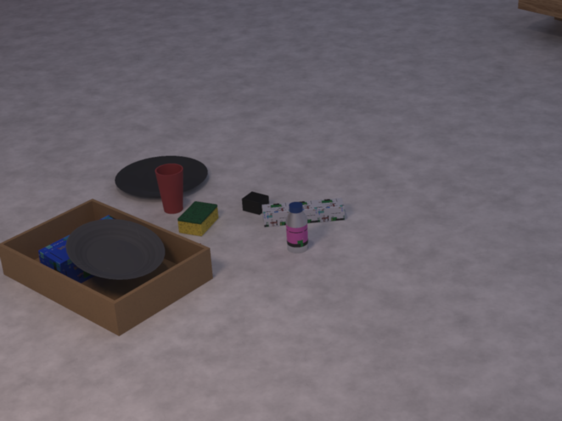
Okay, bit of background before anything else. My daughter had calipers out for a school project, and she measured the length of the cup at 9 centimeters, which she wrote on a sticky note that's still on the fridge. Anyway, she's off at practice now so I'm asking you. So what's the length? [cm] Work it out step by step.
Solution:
True span: about 9.0 cm (from the question)
Answer: 9.0 cm
